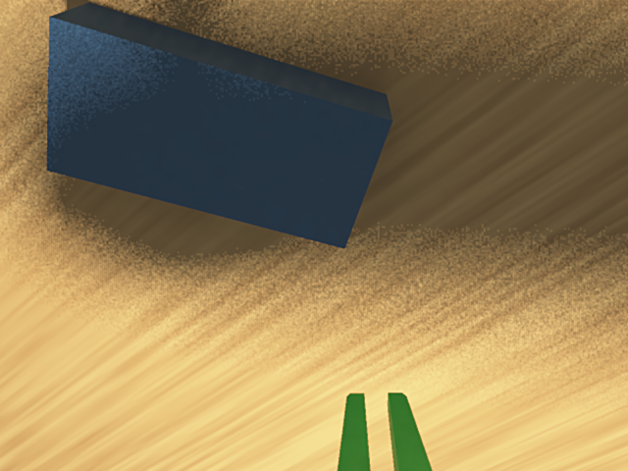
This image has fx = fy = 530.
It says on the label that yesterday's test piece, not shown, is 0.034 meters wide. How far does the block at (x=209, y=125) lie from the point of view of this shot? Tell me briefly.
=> It's 0.148 meters away.
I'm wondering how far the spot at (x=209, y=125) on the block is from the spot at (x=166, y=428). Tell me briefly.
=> roughly 0.167 meters
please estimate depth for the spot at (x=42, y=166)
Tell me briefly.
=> Around 0.185 meters.
